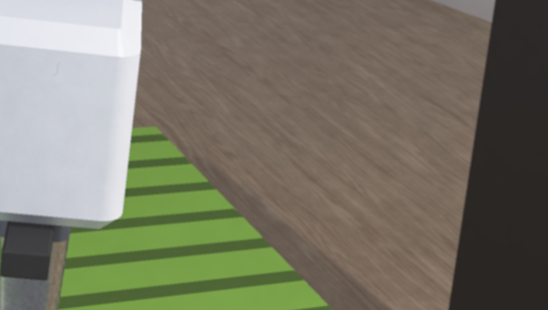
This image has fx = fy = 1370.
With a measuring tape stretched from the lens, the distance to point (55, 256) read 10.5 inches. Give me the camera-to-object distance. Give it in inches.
10.5 inches

